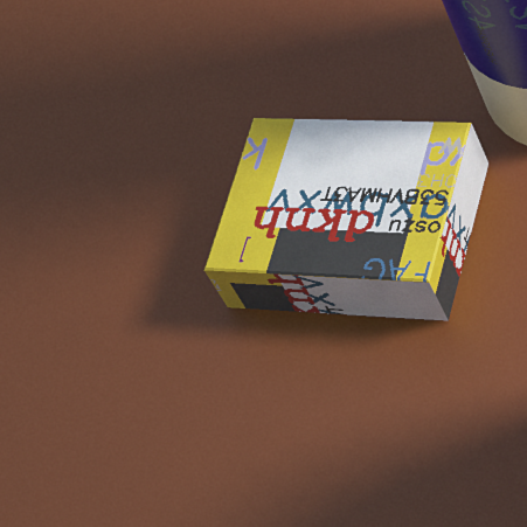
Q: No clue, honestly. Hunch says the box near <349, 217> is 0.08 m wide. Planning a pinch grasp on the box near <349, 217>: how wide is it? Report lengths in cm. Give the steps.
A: Depth ~ 84.7 cm
Edge pixels: (225, 207), (472, 222)
Size in pixels = sqrt((472 - 225)**2 + (222 - 207)**2) = 247 px
Focal length ~ 2210 px
Physical size = depth * size in pixels / focal length = 84.7 * 247 / 2210 = 9.5 cm
